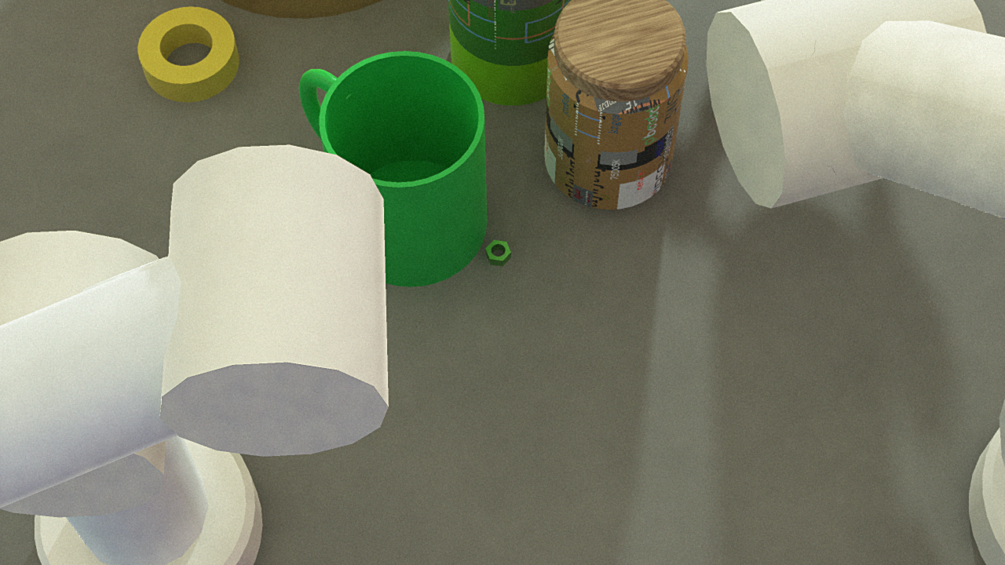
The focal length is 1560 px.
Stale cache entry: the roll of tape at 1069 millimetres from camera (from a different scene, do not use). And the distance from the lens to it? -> 958 millimetres.
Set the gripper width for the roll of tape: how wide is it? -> 57 millimetres.
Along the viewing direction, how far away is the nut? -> 892 millimetres.
